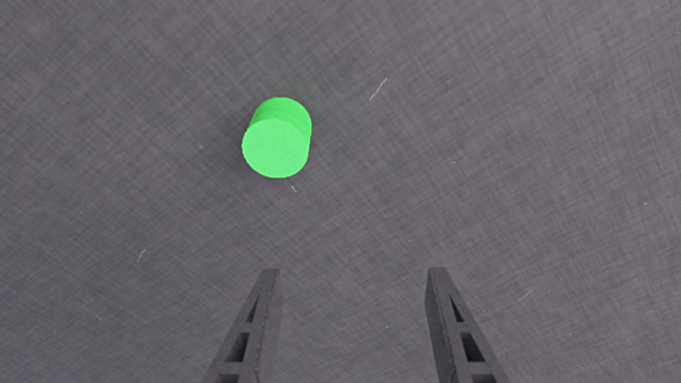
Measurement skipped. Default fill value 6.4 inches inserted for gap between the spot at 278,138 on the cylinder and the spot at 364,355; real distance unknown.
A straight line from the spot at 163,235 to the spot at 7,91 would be 4 inches long.
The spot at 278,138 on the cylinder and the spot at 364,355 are 7.6 inches apart.
